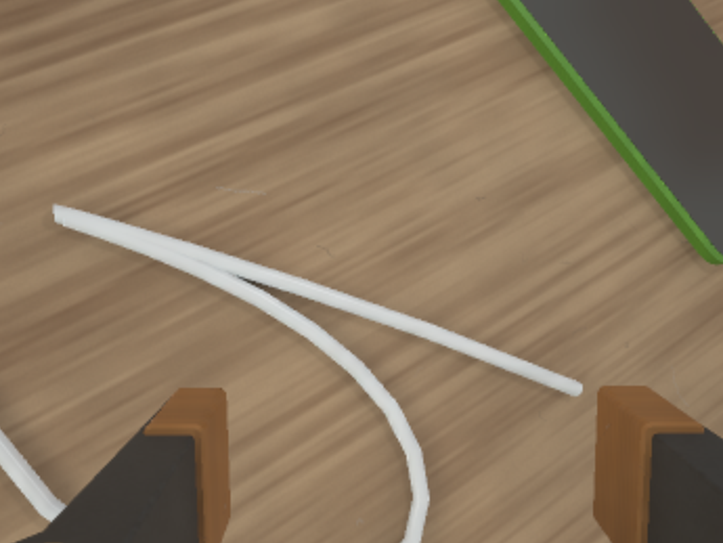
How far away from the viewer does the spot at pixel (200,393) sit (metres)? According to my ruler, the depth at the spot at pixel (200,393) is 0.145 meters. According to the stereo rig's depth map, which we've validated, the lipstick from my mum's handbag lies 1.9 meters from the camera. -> 0.145 meters
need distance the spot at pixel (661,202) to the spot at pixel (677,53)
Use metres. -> 0.076 meters
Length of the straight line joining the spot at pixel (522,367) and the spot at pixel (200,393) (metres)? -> 0.171 meters
